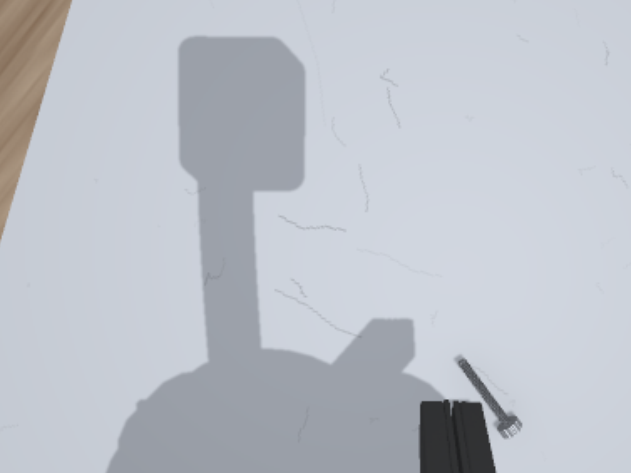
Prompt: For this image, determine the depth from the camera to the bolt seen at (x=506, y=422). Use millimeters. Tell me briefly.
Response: Depth: 165 millimeters.

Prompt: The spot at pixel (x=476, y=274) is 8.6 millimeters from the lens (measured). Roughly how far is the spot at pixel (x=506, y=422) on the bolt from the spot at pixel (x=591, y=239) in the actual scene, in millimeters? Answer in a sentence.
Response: I get 61 millimeters.

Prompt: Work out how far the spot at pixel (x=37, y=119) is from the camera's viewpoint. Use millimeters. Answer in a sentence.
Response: The depth is 180 millimeters.

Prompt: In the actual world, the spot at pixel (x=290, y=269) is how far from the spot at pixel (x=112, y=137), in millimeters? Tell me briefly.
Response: Roughly 63 millimeters in a straight line.

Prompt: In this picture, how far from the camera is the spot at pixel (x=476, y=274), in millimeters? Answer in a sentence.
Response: About 169 millimeters, going by the photo. Is 8.6 millimeters a typo?

